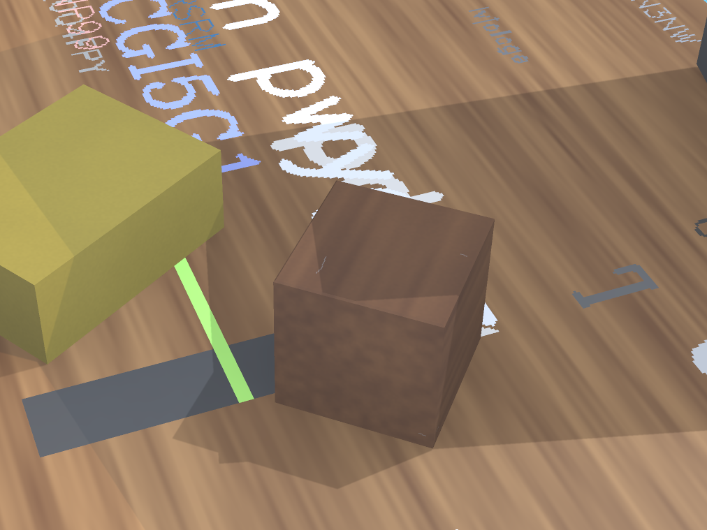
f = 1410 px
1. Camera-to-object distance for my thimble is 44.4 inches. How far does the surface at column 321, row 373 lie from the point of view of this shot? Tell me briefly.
About 9.9 inches.
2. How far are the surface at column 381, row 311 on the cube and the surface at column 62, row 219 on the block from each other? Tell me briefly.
Looks like 2.7 inches.
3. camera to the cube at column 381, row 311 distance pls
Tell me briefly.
Around 9.3 inches.
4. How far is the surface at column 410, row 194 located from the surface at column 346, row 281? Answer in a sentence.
They're about 2.8 inches apart.
